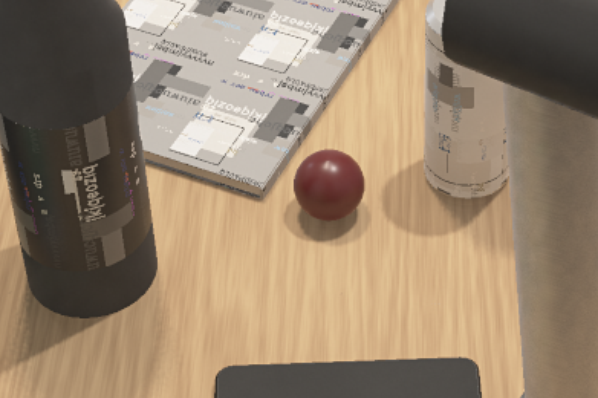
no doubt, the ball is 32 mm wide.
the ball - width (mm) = 32
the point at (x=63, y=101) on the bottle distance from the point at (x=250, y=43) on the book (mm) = 219
